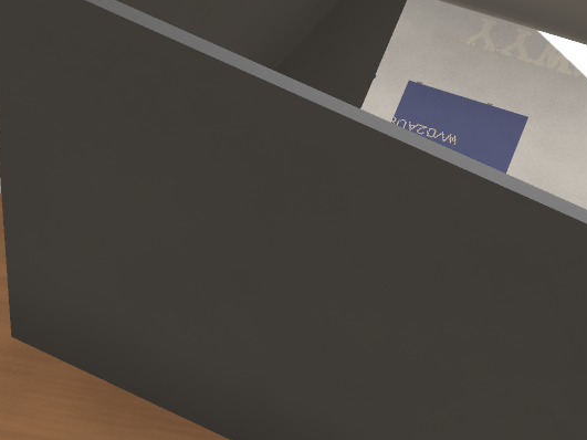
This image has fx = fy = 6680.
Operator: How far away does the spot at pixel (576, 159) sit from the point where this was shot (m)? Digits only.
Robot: 2.17
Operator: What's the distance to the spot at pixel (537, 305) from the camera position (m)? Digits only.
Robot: 2.02
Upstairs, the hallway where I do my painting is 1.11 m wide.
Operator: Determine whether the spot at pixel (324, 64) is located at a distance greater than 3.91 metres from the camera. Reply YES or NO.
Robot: NO
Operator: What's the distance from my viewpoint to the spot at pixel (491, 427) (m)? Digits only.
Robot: 2.07
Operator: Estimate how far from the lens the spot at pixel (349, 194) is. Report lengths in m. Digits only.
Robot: 2.03
